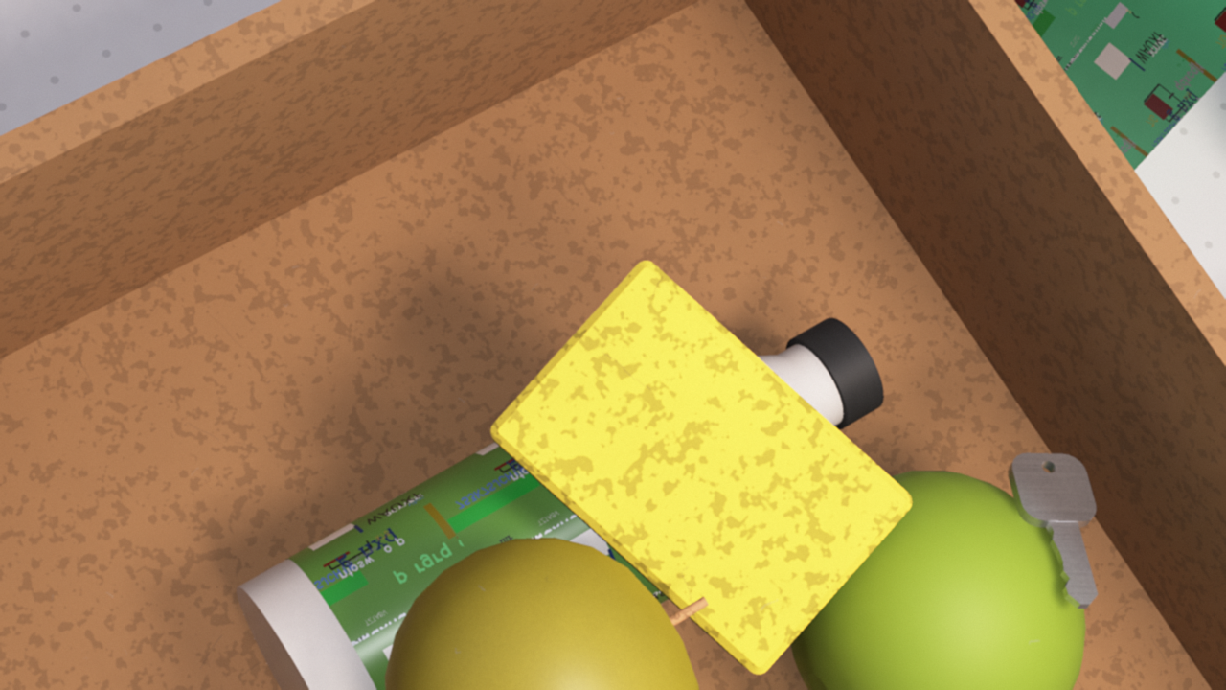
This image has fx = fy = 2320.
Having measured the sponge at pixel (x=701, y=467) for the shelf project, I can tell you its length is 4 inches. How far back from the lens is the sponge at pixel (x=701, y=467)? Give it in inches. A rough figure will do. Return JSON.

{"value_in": 25}

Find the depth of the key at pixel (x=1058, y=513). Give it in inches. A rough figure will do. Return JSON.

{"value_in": 27}

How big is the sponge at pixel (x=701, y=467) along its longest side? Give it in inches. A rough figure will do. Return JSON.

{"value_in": 4}

